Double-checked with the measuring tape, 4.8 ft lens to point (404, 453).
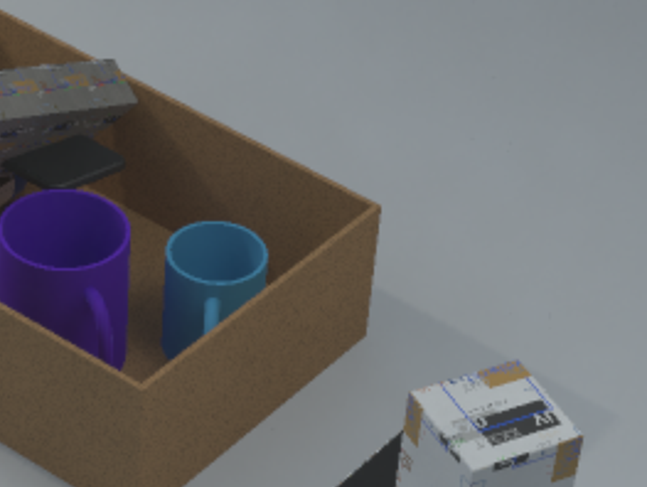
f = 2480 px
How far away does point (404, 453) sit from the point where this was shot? 4.8 ft.
